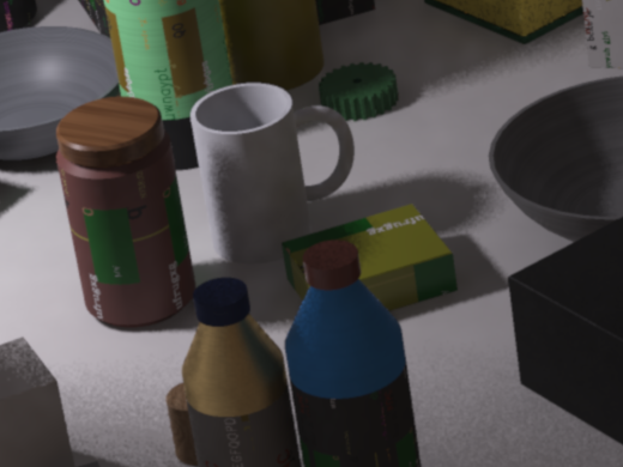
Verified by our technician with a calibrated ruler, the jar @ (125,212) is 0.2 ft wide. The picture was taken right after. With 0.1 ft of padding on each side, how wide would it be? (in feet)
0.4 ft.

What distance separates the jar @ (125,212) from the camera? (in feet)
5.8 ft.

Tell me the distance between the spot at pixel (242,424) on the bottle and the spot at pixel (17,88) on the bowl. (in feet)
1.7 ft.

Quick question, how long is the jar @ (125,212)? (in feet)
0.4 ft.

